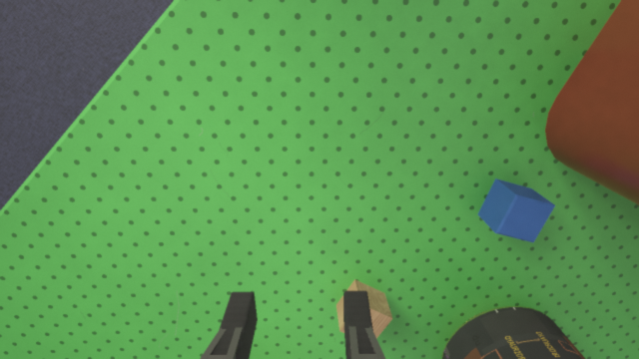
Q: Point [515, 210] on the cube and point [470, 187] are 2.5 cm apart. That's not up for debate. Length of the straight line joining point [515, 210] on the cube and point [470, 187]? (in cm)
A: 2.5 cm
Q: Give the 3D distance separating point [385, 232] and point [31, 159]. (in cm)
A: 99.8 cm
